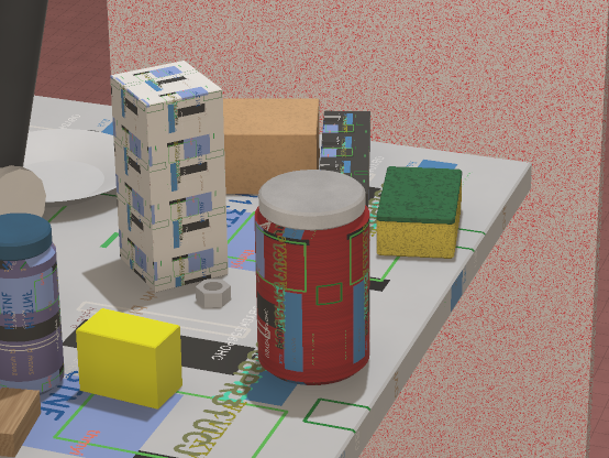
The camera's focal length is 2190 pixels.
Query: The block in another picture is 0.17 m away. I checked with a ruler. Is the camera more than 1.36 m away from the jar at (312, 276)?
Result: yes
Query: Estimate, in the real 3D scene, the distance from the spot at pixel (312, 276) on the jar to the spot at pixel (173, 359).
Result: approximately 0.13 m
